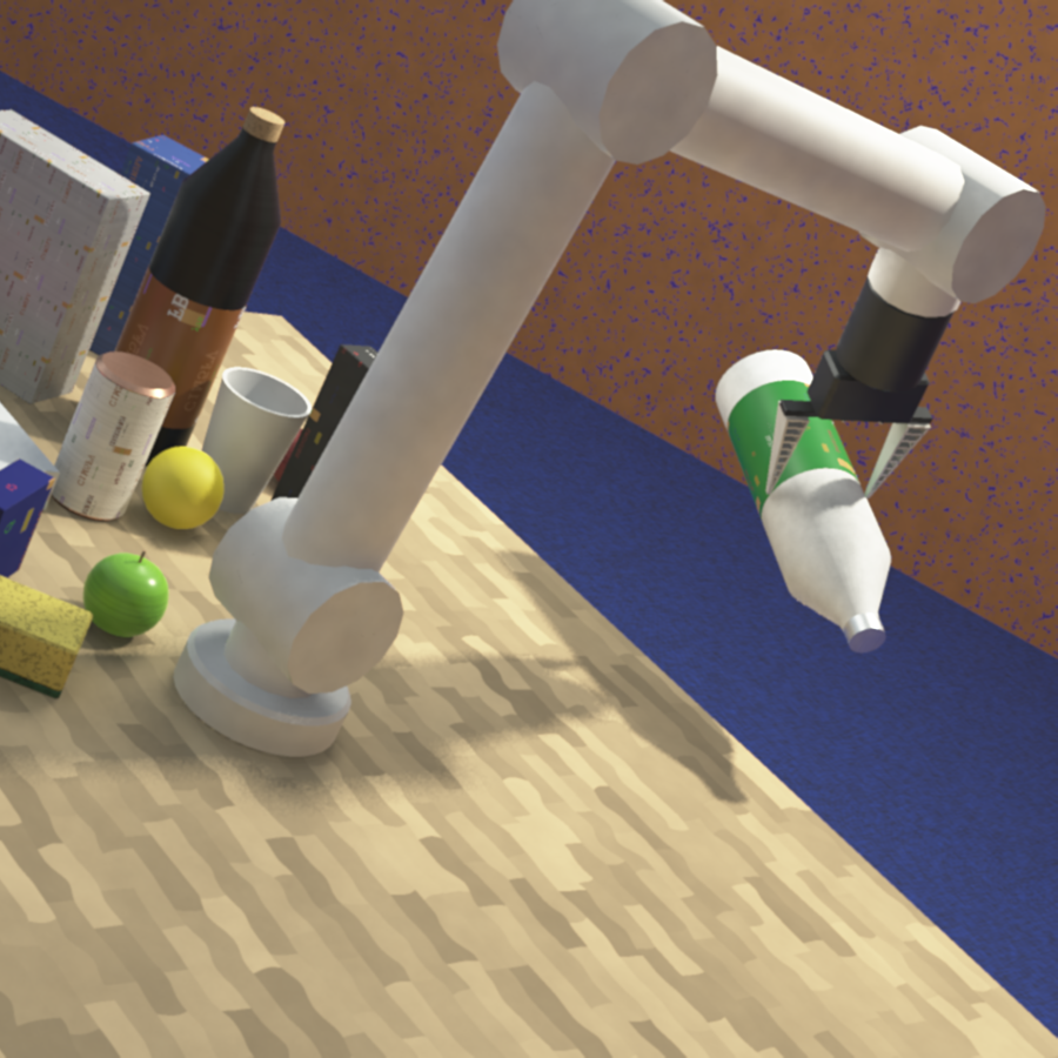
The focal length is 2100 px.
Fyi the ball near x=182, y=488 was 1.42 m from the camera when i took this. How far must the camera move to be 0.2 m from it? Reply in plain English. That would be 1.22 m.
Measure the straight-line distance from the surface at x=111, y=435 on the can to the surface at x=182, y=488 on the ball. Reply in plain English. I get 0.07 m.
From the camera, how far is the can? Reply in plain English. It's 1.38 m away.
